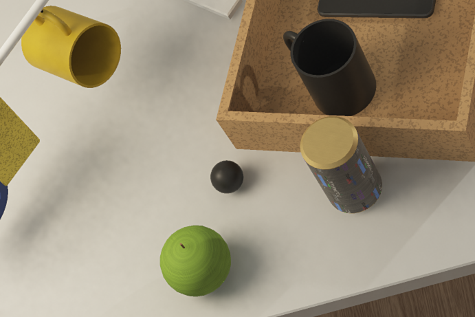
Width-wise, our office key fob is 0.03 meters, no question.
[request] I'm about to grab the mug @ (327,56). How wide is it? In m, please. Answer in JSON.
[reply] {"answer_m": 0.08}
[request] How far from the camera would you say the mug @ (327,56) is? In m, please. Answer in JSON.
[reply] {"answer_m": 1.71}
